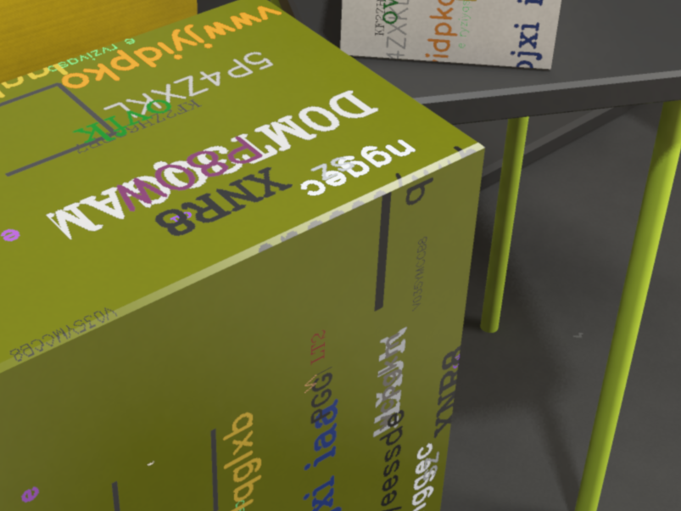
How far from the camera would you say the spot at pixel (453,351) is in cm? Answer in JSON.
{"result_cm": 24.1}

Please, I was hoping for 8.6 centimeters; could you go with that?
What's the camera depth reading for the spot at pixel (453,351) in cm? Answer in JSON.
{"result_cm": 24.1}

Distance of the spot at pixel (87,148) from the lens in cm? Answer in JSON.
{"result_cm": 21}

